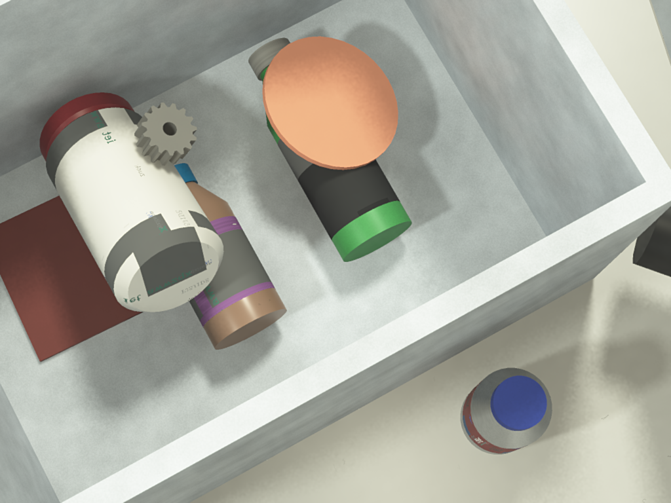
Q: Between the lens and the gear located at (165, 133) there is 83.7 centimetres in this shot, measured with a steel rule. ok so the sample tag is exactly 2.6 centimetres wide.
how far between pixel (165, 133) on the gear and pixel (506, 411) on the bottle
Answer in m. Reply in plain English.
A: I get 0.28 meters.
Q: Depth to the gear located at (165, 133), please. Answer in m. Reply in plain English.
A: It's 0.837 meters away.
